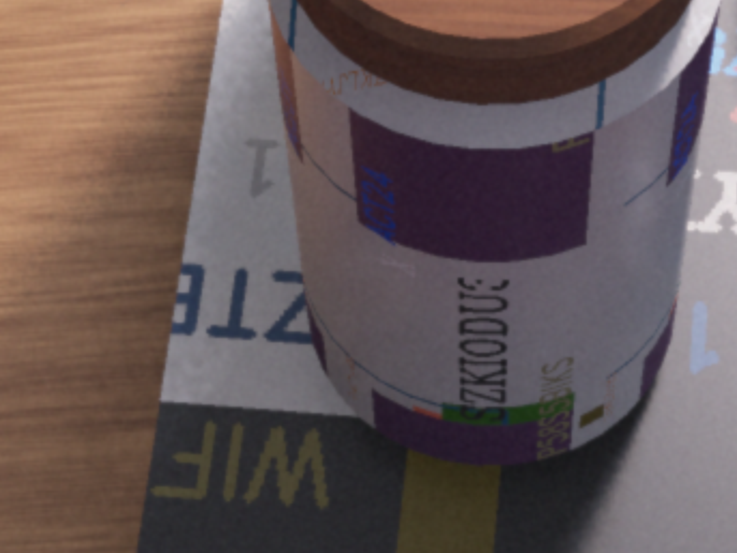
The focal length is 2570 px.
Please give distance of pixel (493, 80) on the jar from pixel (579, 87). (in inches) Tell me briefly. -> Looks like 0.5 in.
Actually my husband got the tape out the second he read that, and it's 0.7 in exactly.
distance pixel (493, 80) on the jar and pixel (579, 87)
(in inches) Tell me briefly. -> Based on your figure, 0.7 in.
